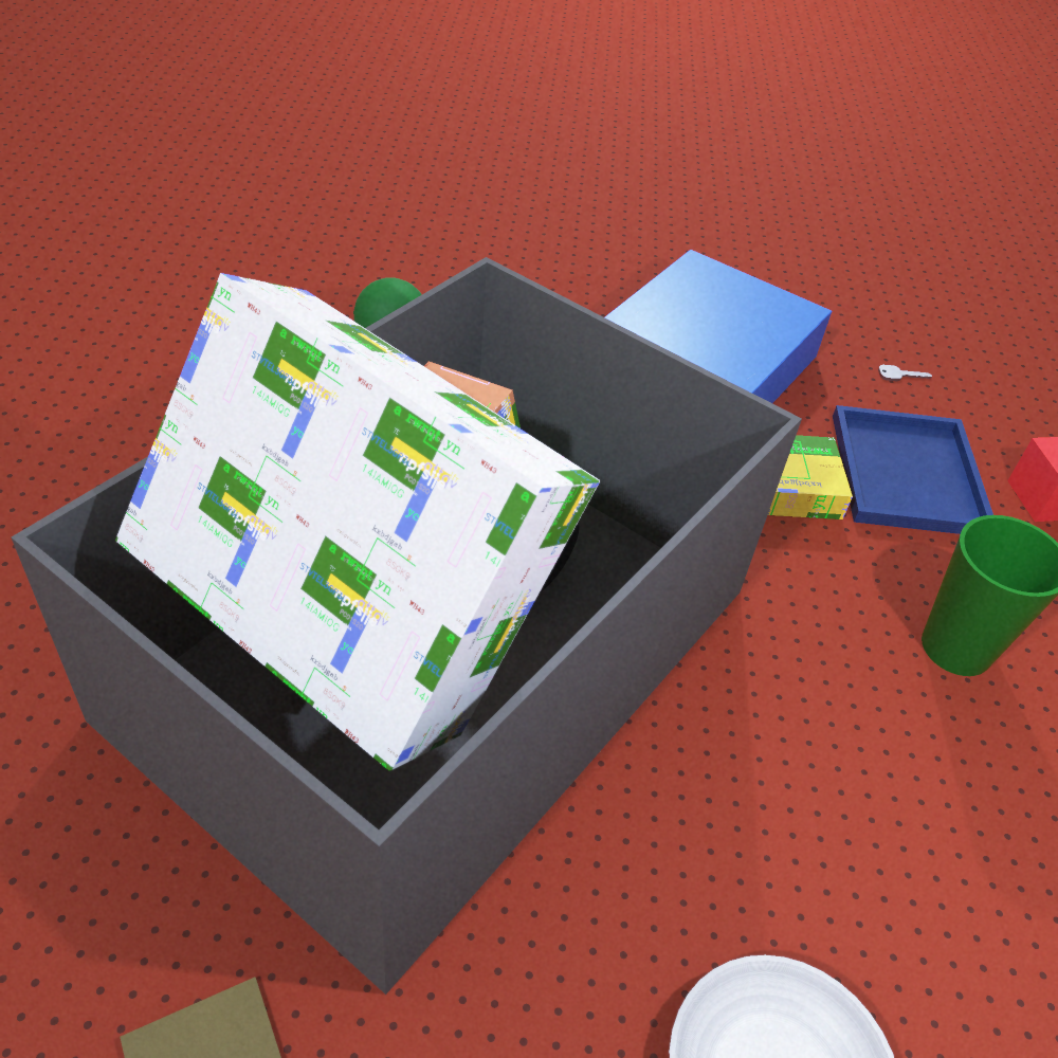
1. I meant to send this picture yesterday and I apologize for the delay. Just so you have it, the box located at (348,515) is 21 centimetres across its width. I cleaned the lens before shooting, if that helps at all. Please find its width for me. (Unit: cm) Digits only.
21
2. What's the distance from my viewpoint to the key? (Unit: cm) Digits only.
98.3
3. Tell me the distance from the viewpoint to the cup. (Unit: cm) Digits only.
68.1
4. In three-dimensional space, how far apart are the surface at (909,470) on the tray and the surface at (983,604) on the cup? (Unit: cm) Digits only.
23.1
